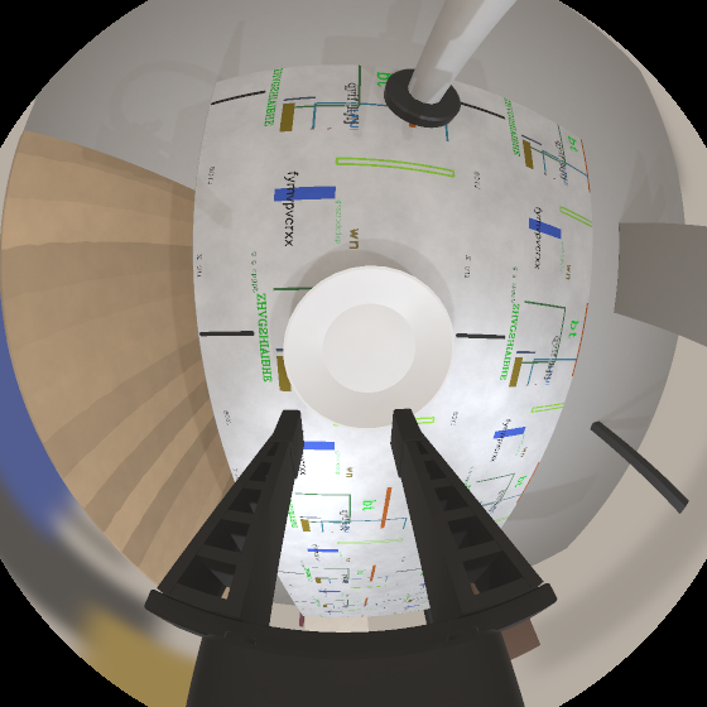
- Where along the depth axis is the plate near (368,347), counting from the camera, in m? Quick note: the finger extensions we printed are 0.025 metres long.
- 0.279 metres
